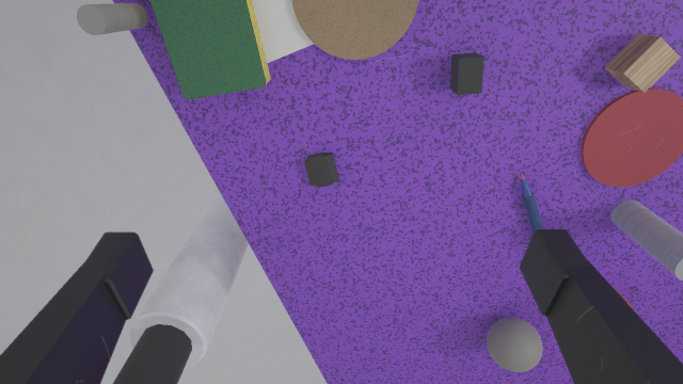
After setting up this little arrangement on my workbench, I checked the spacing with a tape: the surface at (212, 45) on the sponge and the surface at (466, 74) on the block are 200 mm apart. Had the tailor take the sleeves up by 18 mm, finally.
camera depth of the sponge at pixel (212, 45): 303 mm
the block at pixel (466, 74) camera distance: 314 mm
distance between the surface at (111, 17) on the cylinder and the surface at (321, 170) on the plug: 198 mm
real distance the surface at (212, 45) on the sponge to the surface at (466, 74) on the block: 200 mm
